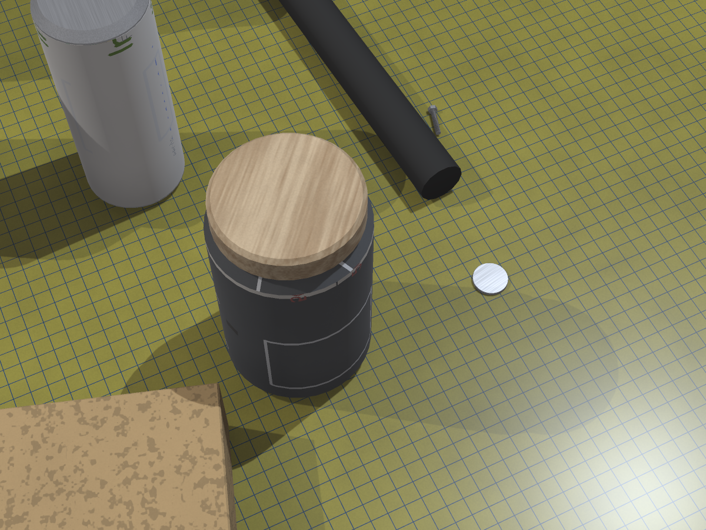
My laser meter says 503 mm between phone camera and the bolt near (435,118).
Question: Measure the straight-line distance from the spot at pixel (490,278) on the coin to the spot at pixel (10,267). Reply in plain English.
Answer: 196 mm

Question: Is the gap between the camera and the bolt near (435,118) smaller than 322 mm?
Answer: No

